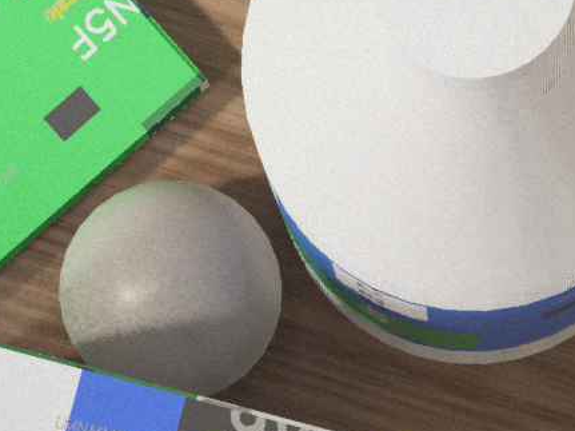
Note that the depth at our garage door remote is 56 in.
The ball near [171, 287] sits 43 in from the camera.
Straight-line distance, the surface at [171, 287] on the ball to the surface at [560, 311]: 4 in.
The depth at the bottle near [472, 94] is 33 in.
